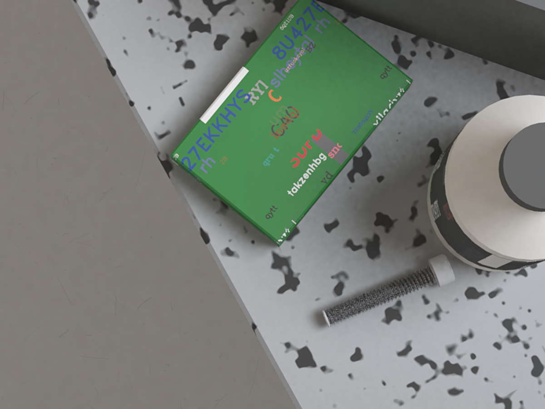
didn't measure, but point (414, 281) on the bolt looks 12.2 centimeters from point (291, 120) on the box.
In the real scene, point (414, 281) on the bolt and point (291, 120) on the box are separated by 8.3 centimeters, point to point.
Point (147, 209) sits 151.2 centimeters from the camera.
